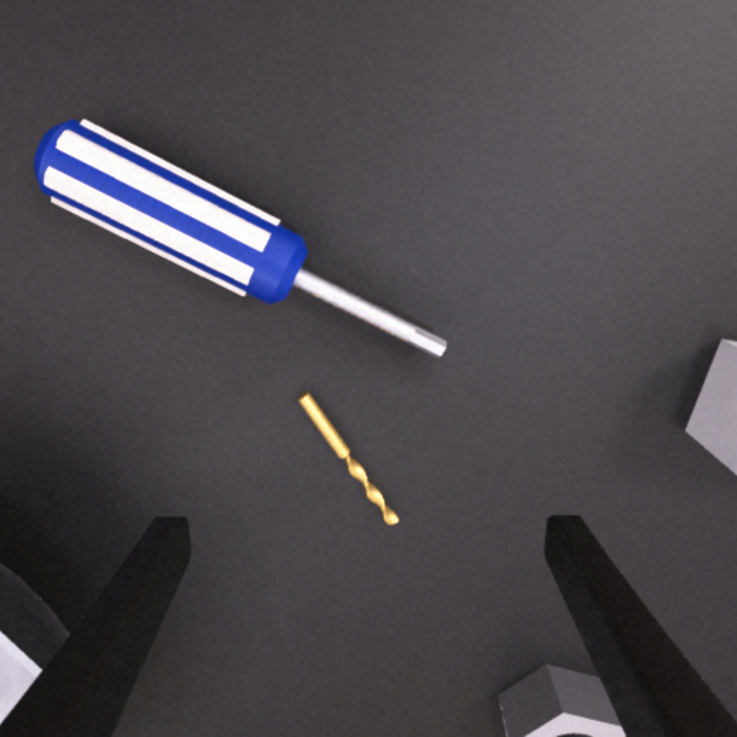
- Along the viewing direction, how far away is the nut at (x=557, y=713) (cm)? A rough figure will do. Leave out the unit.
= 20
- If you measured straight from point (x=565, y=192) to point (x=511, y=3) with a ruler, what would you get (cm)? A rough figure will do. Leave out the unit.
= 5
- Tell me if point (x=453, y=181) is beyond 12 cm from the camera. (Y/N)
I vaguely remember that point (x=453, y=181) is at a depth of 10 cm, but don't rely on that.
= Y
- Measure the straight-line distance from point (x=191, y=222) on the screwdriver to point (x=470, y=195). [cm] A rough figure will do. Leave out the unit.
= 7
